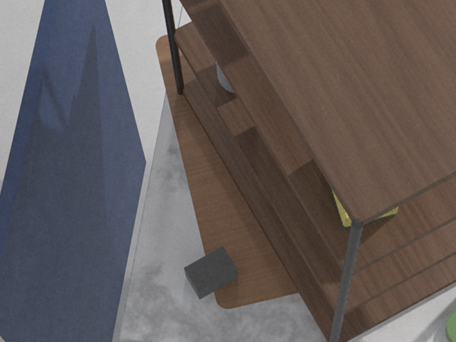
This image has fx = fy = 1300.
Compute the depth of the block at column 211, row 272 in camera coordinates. 168 cm.
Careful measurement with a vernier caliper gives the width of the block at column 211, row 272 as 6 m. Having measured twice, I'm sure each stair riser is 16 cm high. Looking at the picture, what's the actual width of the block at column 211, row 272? It looks closer to 6 cm, so I'd double-check that 6 m.
